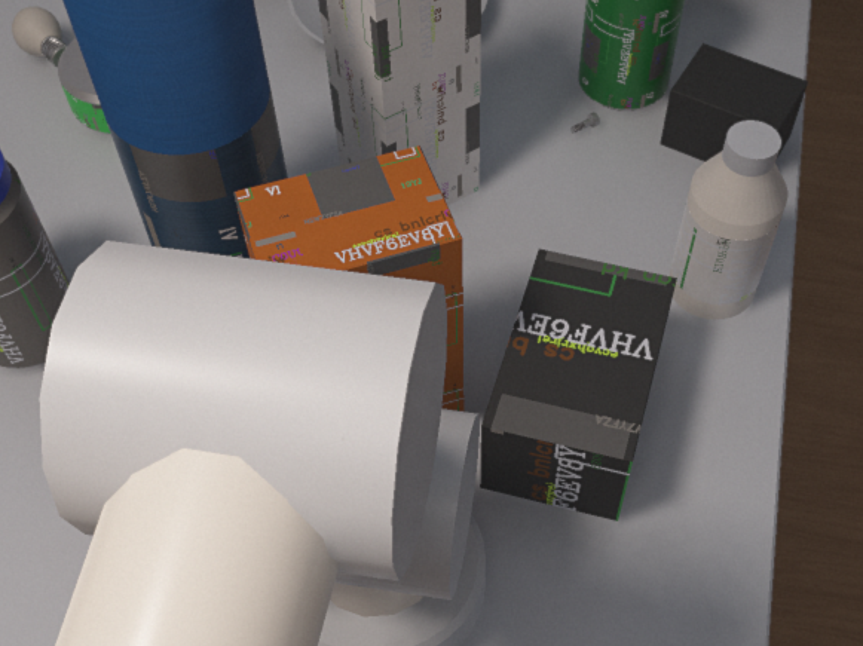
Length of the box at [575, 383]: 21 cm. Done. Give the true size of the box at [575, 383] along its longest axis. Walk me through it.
Real size ~ 21.0 cm (as stated)
So the length is 21.0 cm.
